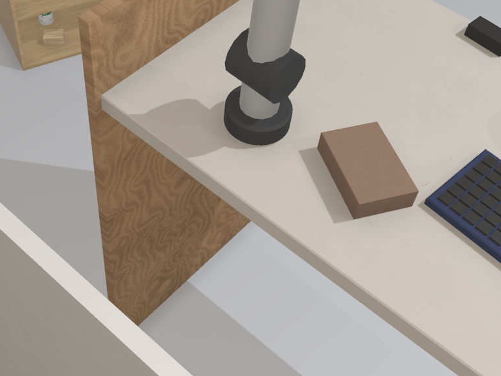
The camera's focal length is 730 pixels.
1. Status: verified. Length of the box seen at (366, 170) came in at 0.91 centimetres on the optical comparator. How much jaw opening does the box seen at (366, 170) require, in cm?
I'd put it at 8.8 centimetres.
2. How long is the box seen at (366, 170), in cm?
0.91 centimetres can't be right. It looks like about 12.4 centimetres.
